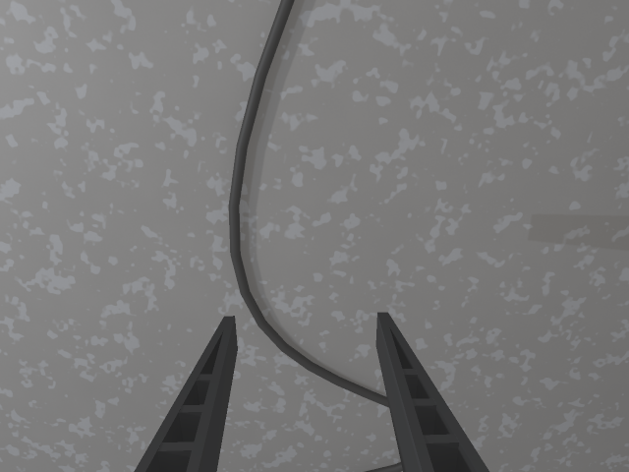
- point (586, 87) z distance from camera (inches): 8.8
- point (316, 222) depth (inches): 9.9
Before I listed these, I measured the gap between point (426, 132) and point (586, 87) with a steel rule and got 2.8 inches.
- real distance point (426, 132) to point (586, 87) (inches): 2.8
